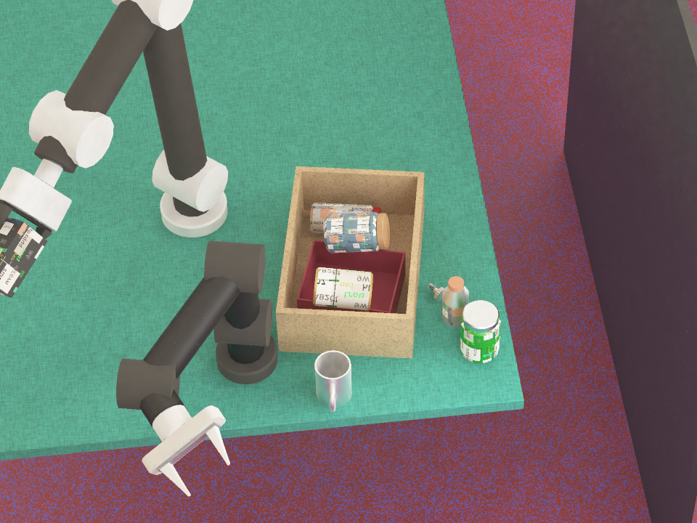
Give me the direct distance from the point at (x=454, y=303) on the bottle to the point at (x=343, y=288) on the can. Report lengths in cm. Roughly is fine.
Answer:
Around 22 centimeters.
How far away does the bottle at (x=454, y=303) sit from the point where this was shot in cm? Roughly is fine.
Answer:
Around 397 centimeters.
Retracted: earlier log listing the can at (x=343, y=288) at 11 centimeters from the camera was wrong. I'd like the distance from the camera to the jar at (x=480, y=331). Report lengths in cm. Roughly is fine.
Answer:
Around 390 centimeters.
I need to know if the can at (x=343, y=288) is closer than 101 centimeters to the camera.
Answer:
No.
